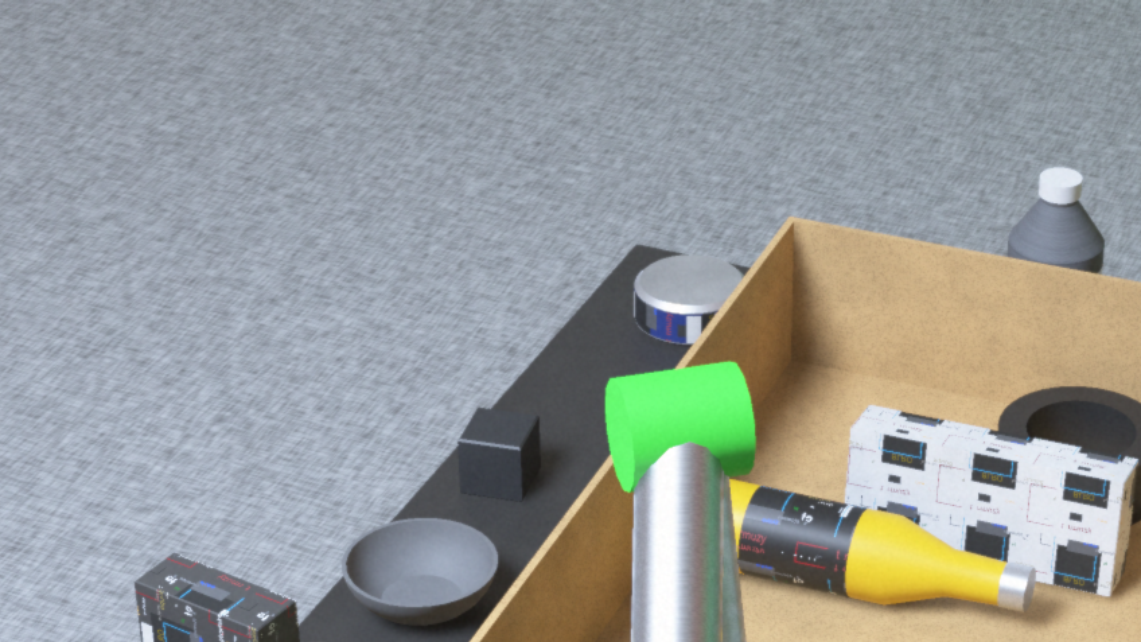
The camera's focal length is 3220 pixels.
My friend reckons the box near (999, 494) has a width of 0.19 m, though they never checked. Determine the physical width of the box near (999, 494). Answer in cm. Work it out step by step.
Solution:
Depth ≈ 213.6 cm
Edge pixels: (976, 554), (1001, 432)
Apparent span = sqrt((1001 - 976)^2 + (554 - 432)^2) = 125 px
Actual span = depth * apparent span / focal length = 213.6 * 125 / 3220 = 8.3 cm
